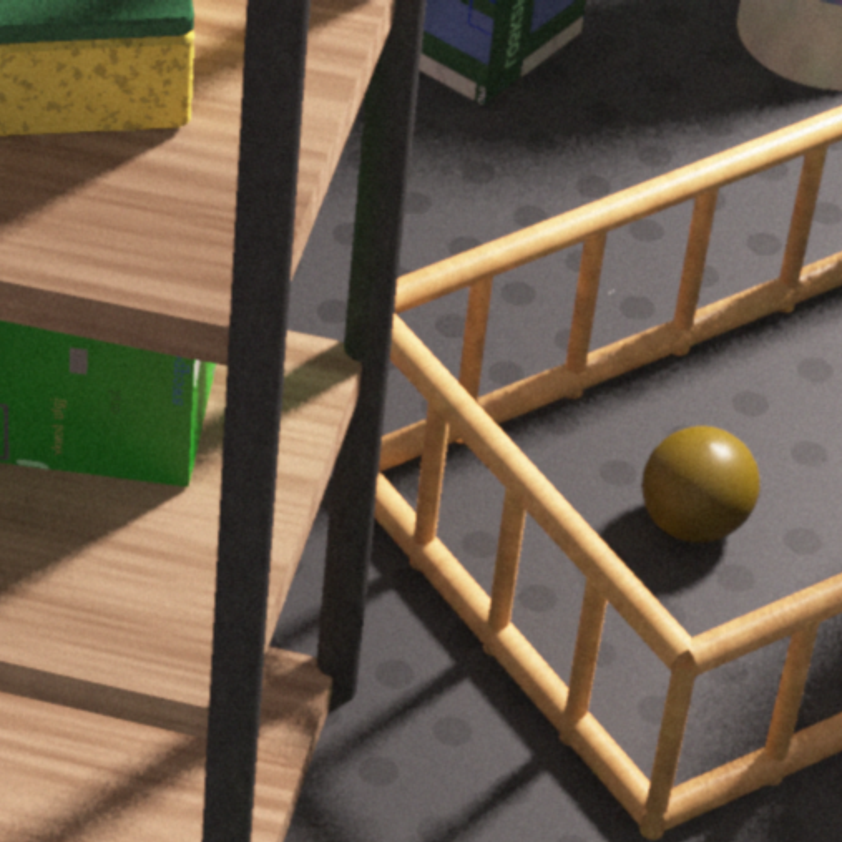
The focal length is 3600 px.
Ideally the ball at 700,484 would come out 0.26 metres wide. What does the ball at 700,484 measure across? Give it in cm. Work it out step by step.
Distance from the camera ≈ 122.3 cm
Edge pixels: (641, 484), (759, 484)
Size in pixels = 759 - 641 = 118 px
Real size = distance from the camera · size in pixels / focal length = 122.3 · 118 / 3600 = 4.0 cm
